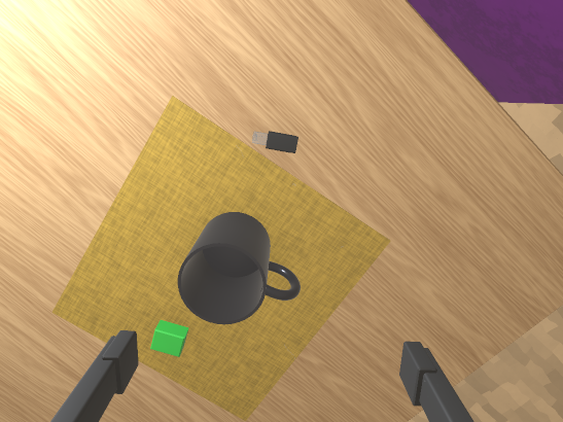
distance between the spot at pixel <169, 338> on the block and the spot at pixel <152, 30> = 13 in
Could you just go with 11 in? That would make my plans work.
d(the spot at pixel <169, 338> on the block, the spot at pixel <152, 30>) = 13 in
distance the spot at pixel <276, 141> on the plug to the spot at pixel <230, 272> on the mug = 6 in
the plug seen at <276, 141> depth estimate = 17 in
